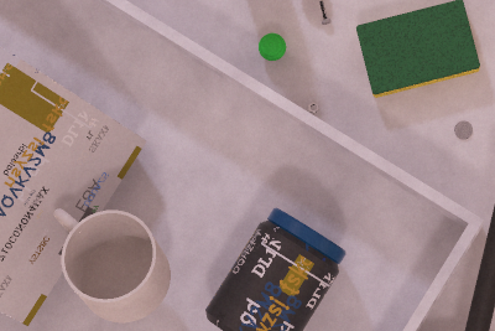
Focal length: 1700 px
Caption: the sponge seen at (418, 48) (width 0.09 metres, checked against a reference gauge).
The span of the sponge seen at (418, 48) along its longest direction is 0.13 metres.
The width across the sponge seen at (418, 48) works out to 0.09 metres.
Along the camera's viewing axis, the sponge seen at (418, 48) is 2.07 metres out.
